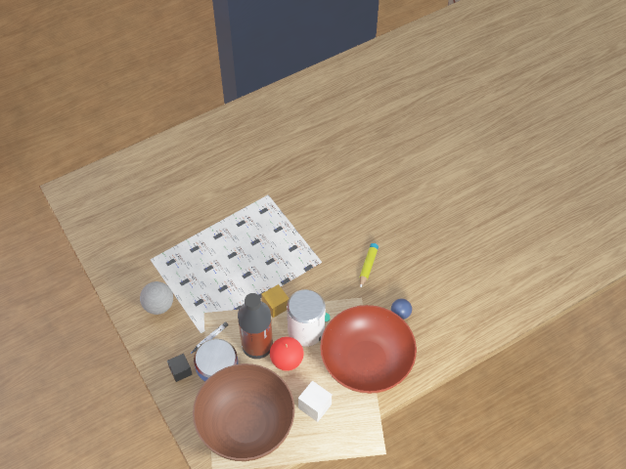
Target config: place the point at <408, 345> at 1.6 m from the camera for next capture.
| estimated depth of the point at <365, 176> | 2.1 m |
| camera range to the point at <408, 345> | 1.84 m |
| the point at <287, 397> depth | 1.76 m |
